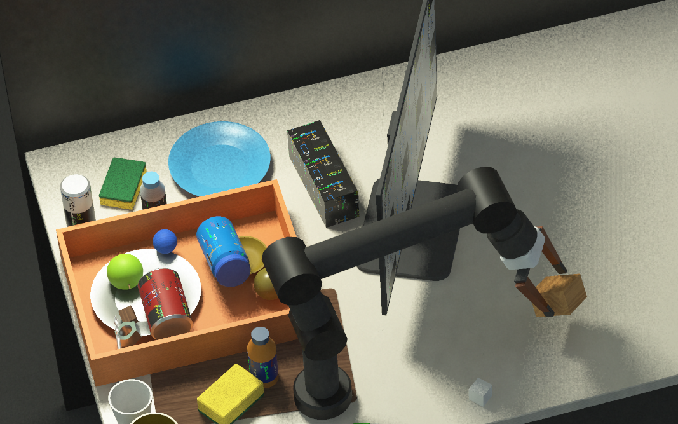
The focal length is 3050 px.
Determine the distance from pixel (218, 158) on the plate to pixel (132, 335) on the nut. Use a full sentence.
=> The 3D distance between pixel (218, 158) on the plate and pixel (132, 335) on the nut comes to 0.46 meters.
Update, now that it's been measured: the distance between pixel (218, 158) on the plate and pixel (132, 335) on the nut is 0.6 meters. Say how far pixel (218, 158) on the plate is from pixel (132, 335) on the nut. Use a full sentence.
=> The 3D distance between pixel (218, 158) on the plate and pixel (132, 335) on the nut comes to 0.6 meters.
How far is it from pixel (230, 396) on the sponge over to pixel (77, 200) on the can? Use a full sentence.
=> The vector from pixel (230, 396) on the sponge to pixel (77, 200) on the can has a length of 0.61 meters.
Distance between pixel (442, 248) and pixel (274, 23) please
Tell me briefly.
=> Pixel (442, 248) and pixel (274, 23) are 0.68 meters apart.
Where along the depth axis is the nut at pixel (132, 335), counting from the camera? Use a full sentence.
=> Along the camera's viewing axis, the nut at pixel (132, 335) is 6.81 meters out.
